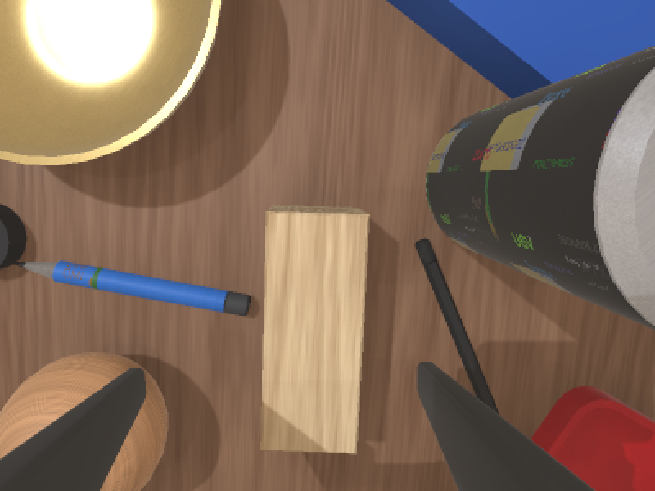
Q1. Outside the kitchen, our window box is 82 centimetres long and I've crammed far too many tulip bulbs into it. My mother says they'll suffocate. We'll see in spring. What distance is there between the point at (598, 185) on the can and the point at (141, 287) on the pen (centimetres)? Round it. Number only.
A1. 18

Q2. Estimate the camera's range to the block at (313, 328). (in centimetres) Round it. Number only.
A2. 17

